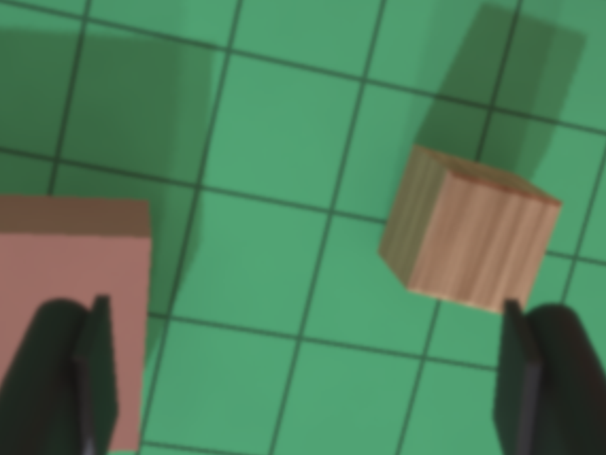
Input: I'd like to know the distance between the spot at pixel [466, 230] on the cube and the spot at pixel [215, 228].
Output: 5.8 centimetres
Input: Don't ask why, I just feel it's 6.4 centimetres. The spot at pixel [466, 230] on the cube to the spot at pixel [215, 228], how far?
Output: 5.8 centimetres
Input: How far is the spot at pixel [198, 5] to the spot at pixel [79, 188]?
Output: 4.9 centimetres
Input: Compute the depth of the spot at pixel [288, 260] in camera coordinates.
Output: 22.8 centimetres
